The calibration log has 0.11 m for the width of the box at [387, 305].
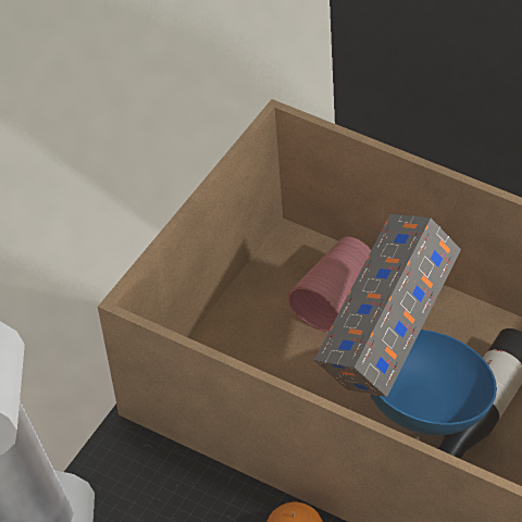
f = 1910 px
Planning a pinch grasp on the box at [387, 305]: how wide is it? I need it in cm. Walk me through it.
True span = 11.0 cm (from the question)
Answer: 11.0 cm
